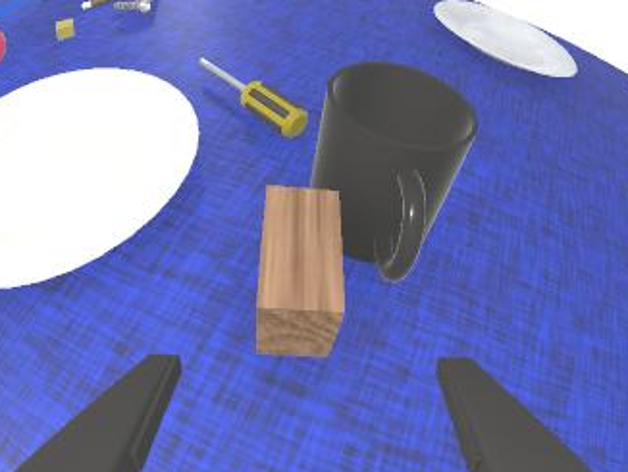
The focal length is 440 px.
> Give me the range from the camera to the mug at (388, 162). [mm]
194 mm
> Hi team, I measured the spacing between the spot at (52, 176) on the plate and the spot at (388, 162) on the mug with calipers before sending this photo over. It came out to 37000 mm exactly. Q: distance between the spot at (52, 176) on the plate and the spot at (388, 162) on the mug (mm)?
Roughly 220 mm. The 37000 mm figure must have the wrong number or unit.
